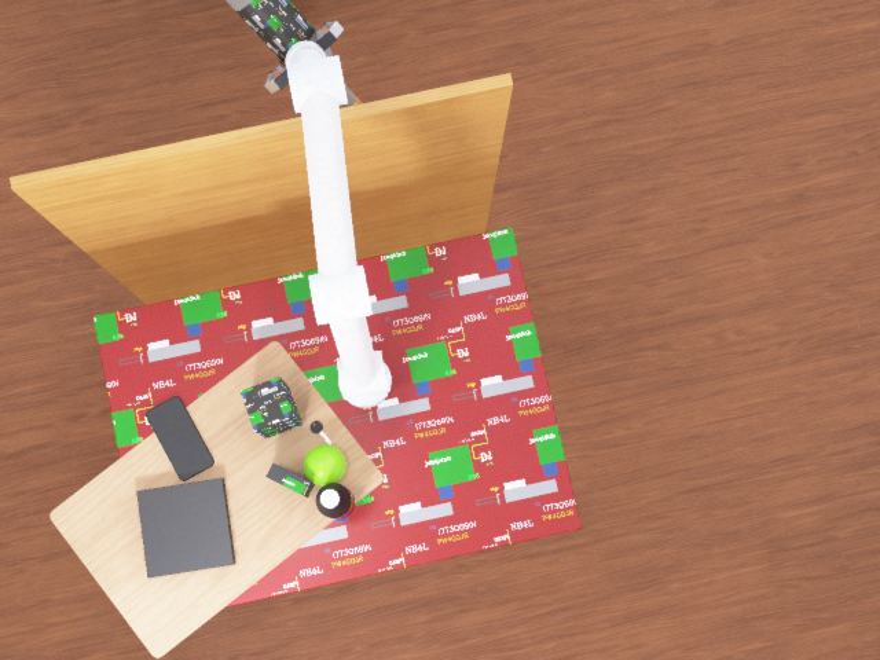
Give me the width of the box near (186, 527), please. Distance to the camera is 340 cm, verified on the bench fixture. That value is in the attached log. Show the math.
Distance = 340.0 cm (from the question)
Edge pixels: (142, 534), (228, 521)
Span in the image = √((228 - 142)² + (534 - 521)²) = 87 px
Focal length ≈ 1450 px
Physical span = distance · span in the image / focal length = 340.0 · 87 / 1450 = 20.4 cm
